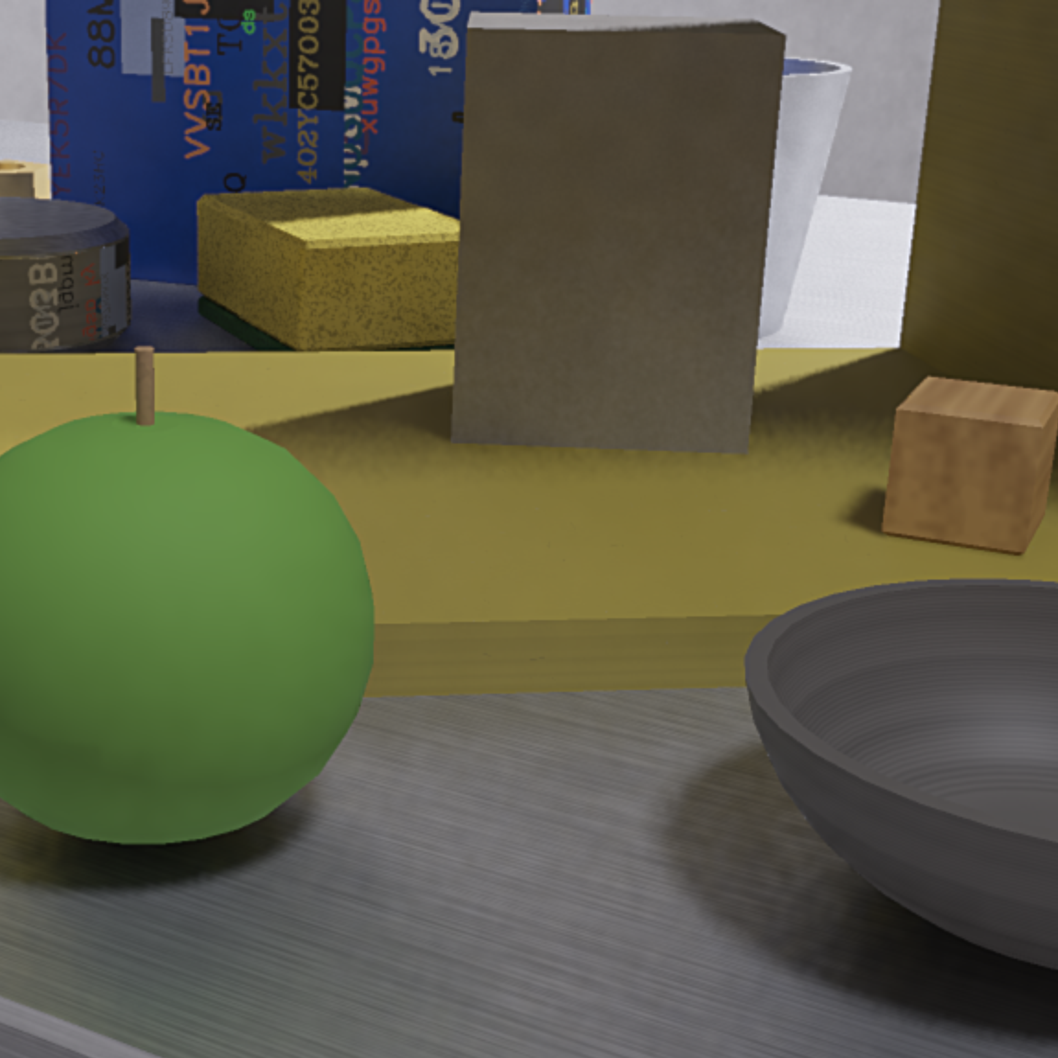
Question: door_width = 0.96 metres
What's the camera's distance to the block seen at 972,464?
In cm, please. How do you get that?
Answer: Actual size ≈ 2.8 cm
Edge pixels: (892, 452), (1050, 475)
Apparent size = √((1050 - 892)² + (475 - 452)²) = 160 px
Focal length ≈ 1920 px
Distance from the camera = focal length · actual size / apparent size = 1920 · 2.8 / 160 = 33.6 cm
